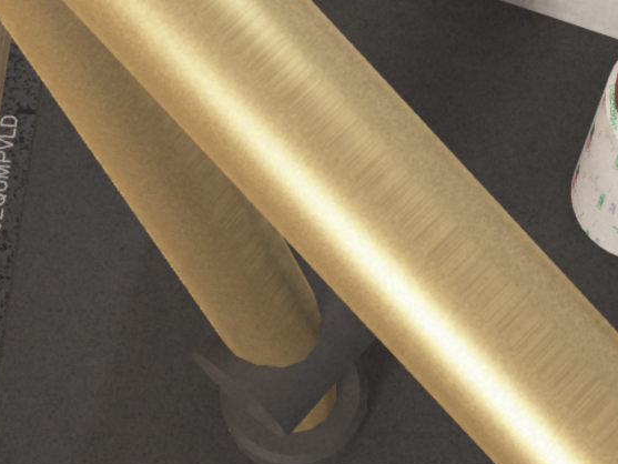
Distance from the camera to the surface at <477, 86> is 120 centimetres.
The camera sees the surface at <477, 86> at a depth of 120 centimetres.
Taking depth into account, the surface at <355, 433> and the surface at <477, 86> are 28.8 centimetres apart.
